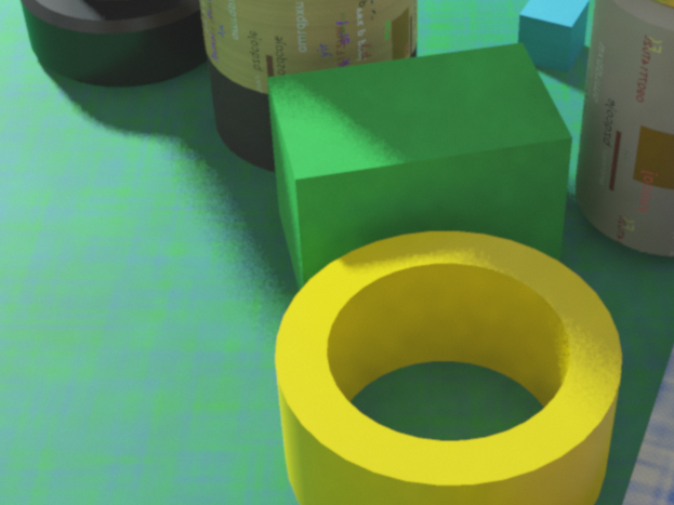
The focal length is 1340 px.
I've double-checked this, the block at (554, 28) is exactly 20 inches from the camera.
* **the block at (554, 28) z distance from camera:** 20 inches
